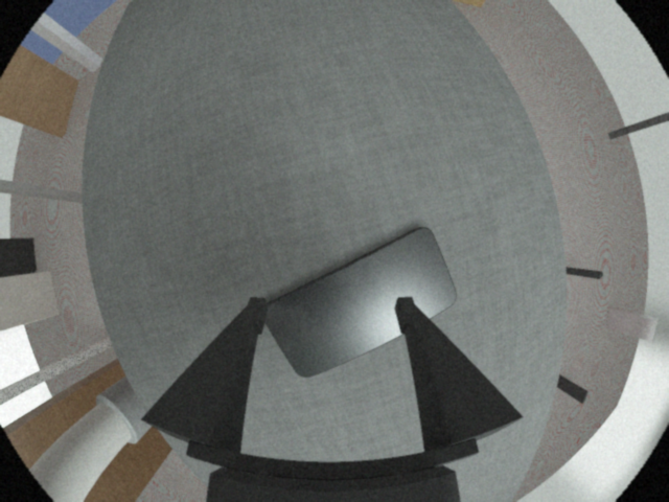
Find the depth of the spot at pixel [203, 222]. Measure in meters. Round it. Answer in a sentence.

The depth is 0.18 m.

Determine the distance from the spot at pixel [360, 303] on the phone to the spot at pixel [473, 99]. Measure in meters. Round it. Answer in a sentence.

My estimate is 0.23 m.

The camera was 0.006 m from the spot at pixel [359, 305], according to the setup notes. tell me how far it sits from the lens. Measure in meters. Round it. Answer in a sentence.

About 0.17 m, going by the photo. Is 0.006 m a typo?

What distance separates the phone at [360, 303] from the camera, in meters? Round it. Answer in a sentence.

The phone at [360, 303] sits about 0.17 m away.

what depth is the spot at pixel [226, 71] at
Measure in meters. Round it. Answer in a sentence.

Its depth is about 0.17 m.

